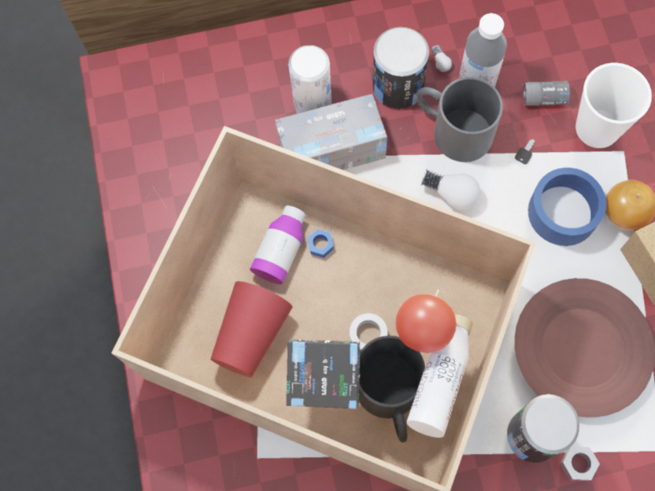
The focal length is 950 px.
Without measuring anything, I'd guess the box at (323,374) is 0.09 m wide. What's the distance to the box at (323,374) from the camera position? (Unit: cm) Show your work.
Physical span ≈ 8.4 cm
Edges: (286, 372), (359, 375)
Span in pixels = √((359 − 286)² + (375 − 372)²) = 73 px
Distance = focal length × physical span / span in pixels = 950 × 8.4 / 73 = 109.3 cm
